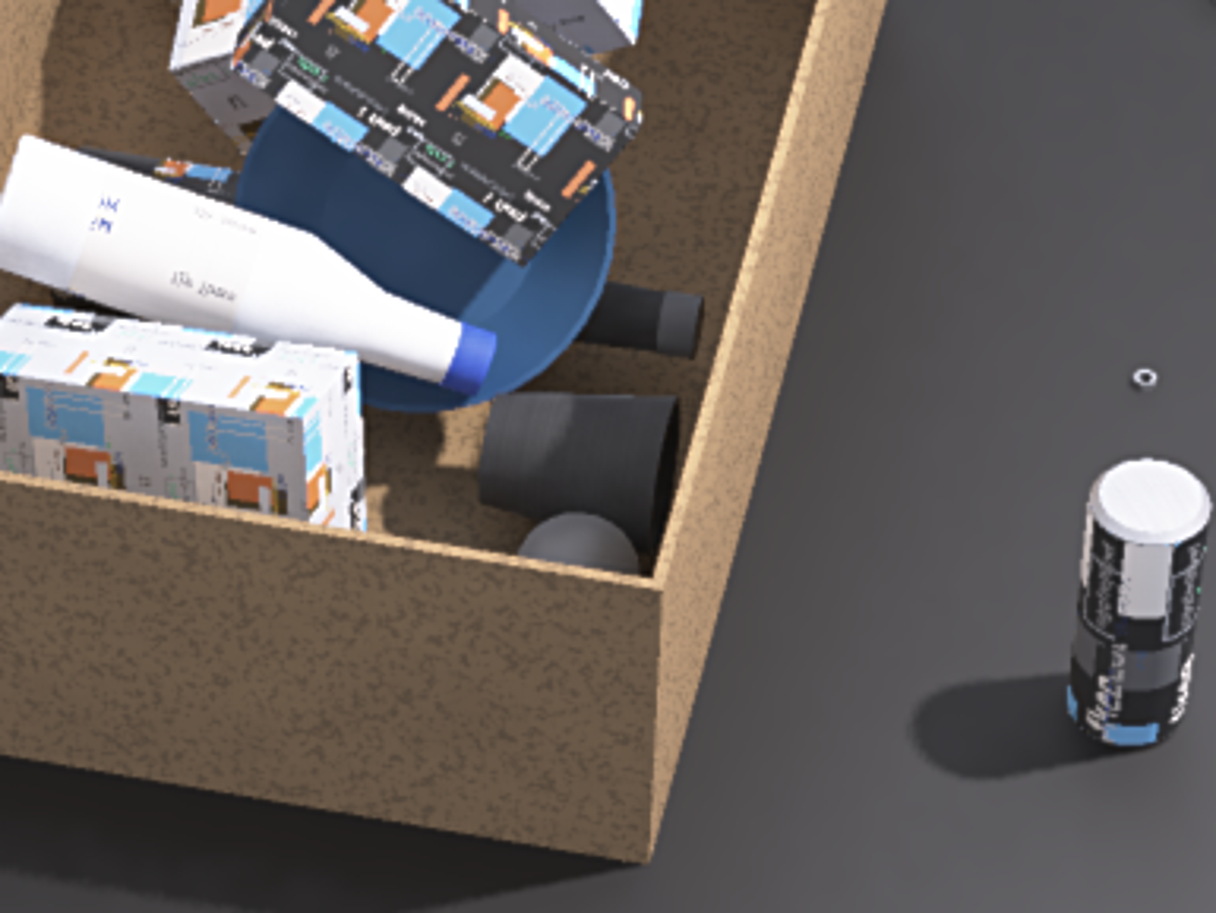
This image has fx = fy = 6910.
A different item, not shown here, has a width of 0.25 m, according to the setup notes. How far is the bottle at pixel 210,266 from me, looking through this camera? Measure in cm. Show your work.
Physical size ≈ 5.3 cm
Endpoints: (226, 333), (264, 223)
Size in pixels = √((264 − 226)² + (333 − 223)²) = 116 px
Distance from the camera = focal length × physical size ÷ size in pixels = 6910 × 5.3 ÷ 116 = 315.7 cm
